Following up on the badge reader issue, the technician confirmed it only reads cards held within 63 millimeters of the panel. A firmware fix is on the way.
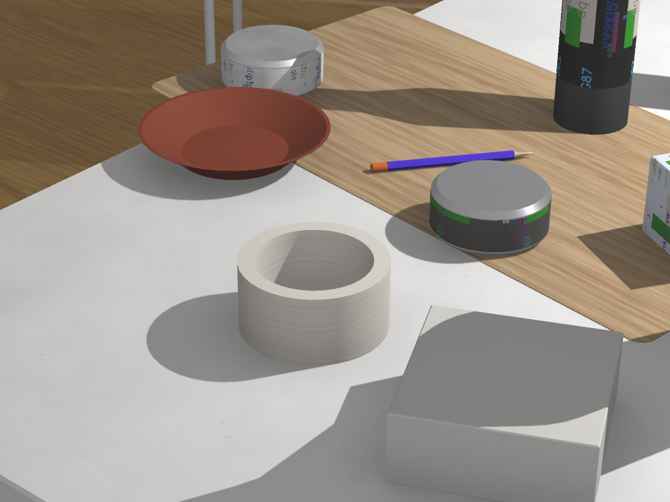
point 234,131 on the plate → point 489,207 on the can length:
259 millimeters
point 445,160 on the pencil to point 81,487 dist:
450 millimeters
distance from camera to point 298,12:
3968 millimeters
